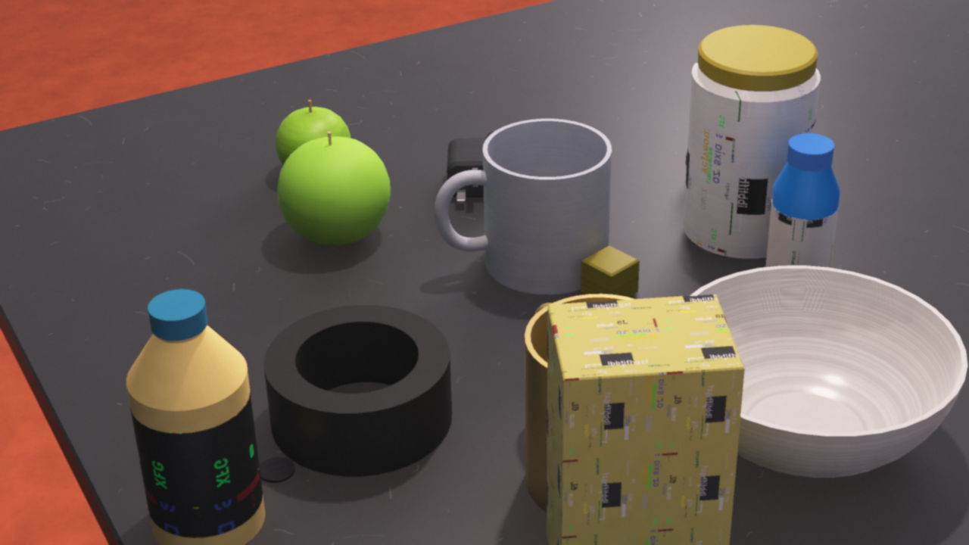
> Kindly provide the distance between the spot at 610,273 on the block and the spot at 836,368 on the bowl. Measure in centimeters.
16.8 cm
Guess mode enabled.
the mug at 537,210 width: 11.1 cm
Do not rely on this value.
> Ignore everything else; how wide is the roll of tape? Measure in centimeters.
11.1 cm
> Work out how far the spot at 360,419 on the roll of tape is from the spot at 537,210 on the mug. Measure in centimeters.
22.6 cm
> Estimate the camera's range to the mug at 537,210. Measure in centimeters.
106.2 cm
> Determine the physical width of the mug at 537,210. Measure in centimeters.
12.1 cm
